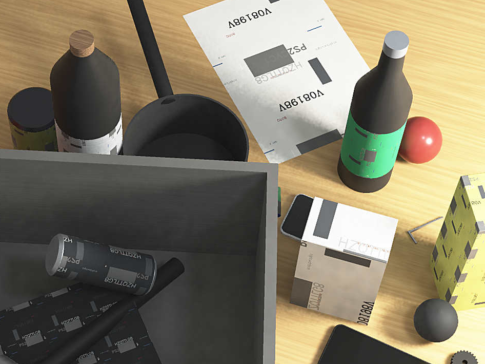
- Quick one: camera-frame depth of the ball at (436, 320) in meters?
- 1.66 m
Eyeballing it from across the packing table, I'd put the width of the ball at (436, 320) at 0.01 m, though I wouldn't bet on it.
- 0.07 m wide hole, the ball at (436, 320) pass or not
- Yes
